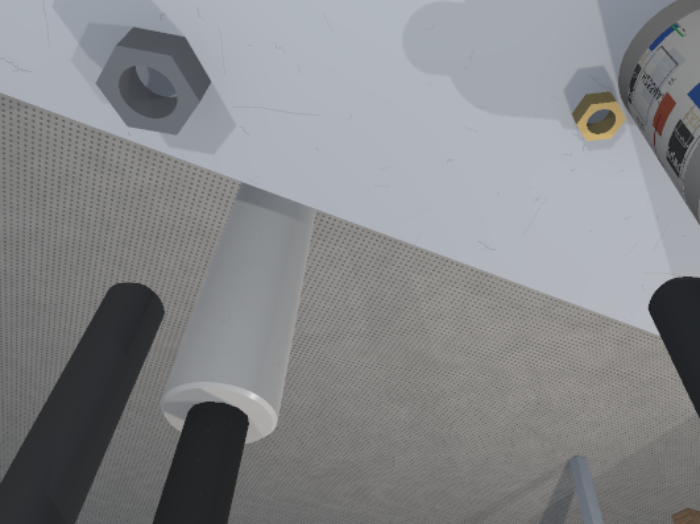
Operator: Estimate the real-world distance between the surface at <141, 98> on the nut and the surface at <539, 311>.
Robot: 1260 mm
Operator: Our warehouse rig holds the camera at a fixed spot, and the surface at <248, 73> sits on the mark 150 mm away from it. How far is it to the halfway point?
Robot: 75 mm
